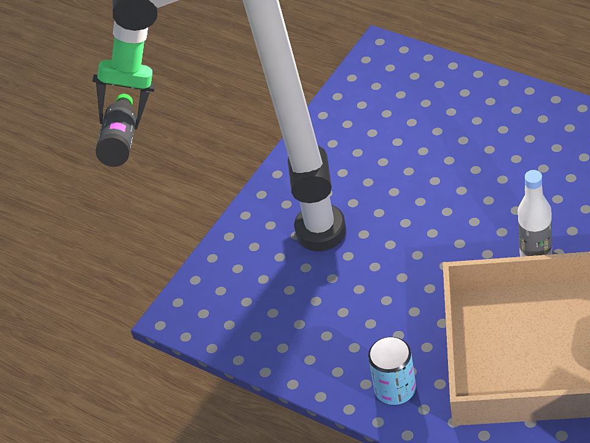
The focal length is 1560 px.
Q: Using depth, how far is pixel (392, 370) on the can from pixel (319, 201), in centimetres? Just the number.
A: 40
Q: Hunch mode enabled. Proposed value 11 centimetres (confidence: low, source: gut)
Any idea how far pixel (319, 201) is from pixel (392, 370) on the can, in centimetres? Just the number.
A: 40
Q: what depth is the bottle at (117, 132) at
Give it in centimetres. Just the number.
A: 265
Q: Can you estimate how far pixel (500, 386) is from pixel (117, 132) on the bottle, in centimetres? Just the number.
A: 80
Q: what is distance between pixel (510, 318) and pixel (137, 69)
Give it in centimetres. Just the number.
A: 80
